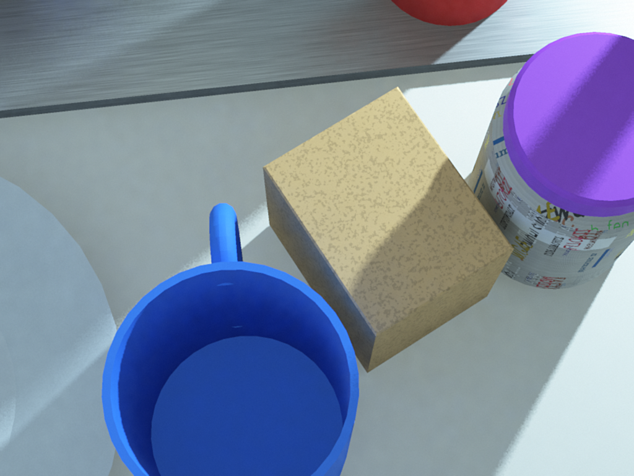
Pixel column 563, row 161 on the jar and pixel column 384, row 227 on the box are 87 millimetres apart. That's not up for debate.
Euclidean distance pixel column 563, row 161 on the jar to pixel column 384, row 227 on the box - 87 millimetres
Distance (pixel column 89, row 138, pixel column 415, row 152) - 197 millimetres
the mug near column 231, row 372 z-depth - 619 millimetres
